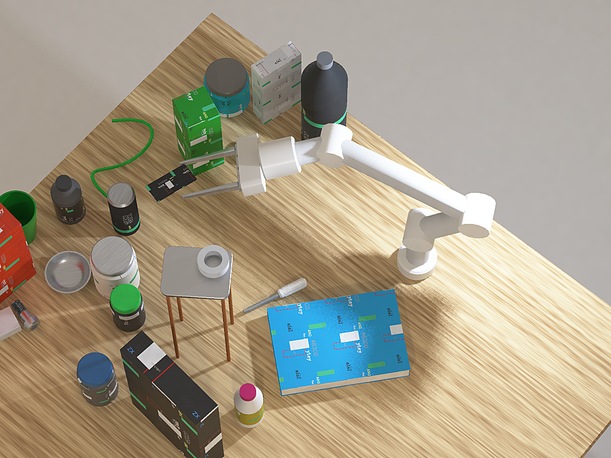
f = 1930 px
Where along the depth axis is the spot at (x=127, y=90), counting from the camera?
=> 4.8 metres
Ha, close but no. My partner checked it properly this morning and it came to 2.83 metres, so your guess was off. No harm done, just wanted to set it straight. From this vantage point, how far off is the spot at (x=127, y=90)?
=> 2.83 metres
